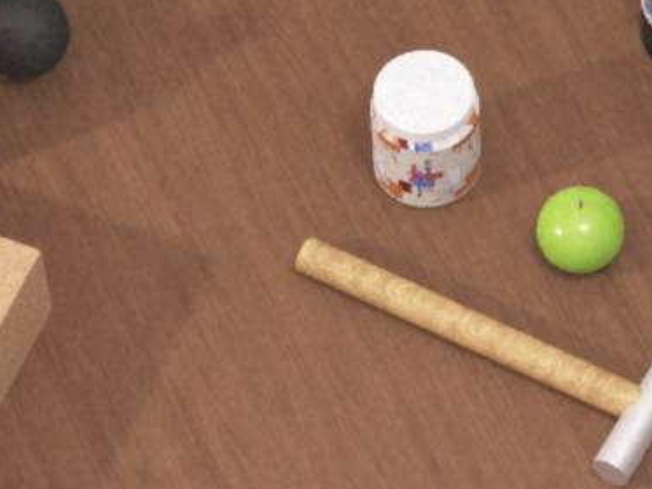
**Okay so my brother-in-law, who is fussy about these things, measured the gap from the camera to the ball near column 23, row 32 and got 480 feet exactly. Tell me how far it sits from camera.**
480 feet can't be right. It looks like about 10 feet.

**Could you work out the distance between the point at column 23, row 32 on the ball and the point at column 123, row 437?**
~1 foot

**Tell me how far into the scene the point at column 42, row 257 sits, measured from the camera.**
~10 feet

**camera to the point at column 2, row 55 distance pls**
~10 feet

